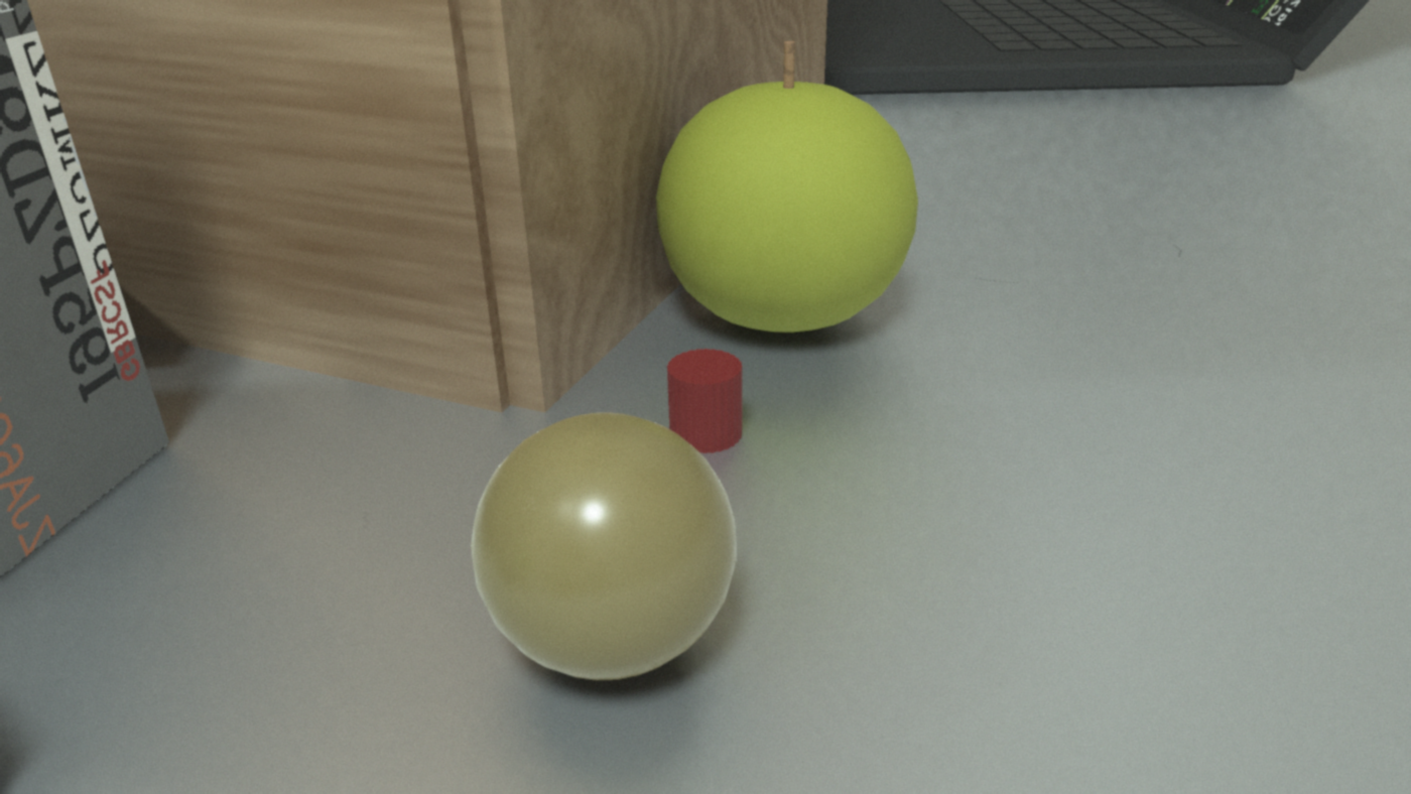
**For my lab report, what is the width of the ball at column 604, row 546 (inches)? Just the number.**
1.5

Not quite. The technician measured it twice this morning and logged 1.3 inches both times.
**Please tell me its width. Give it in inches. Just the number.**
1.3

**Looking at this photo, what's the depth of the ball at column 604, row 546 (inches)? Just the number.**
4.9

